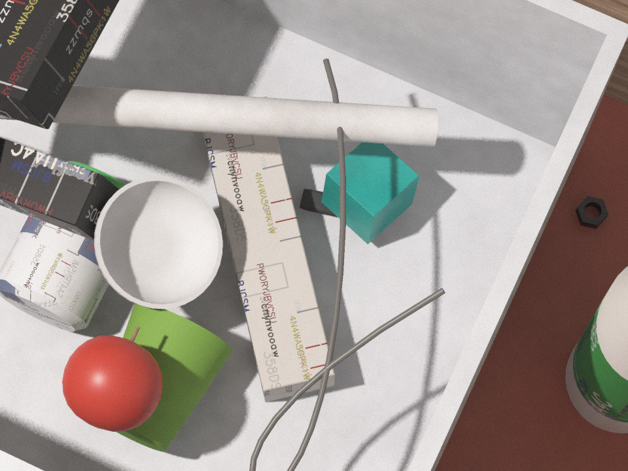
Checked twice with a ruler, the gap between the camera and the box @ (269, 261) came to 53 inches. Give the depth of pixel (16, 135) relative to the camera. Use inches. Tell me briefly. Depth: 55.7 inches.
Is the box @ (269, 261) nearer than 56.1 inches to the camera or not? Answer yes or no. yes
